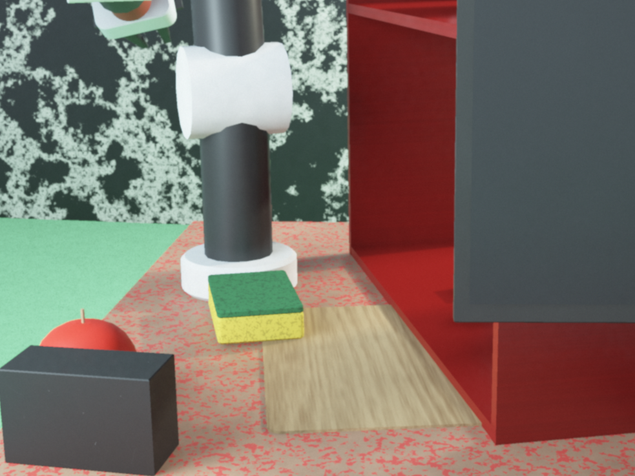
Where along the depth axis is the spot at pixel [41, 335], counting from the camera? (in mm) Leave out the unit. 3052
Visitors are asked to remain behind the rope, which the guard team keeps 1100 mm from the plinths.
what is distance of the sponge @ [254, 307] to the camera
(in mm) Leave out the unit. 924
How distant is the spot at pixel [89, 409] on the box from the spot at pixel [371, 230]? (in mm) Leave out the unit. 554
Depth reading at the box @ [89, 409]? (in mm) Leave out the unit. 692
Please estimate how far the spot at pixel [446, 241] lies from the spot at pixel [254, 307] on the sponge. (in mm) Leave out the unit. 348
